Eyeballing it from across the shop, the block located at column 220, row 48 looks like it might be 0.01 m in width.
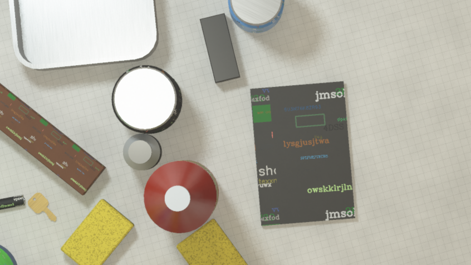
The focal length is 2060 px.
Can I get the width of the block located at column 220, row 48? approx. 0.03 m
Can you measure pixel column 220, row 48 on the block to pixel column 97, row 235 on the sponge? approx. 0.29 m
